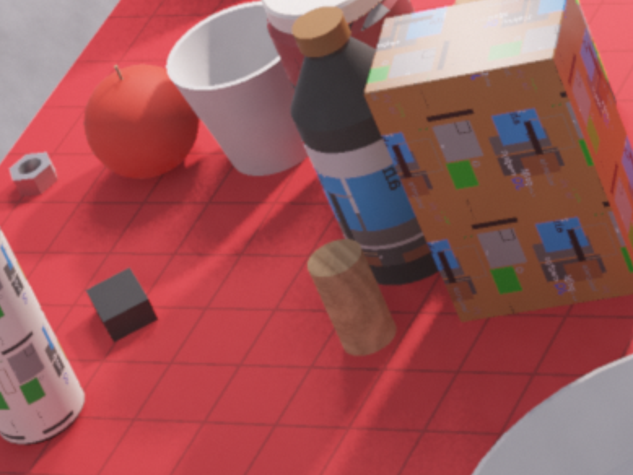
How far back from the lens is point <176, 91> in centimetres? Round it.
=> Estimated at 230 cm.
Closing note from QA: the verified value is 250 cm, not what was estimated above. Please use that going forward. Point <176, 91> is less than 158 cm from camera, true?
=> no
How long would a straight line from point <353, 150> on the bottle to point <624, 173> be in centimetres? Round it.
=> Straight line: 16 cm.
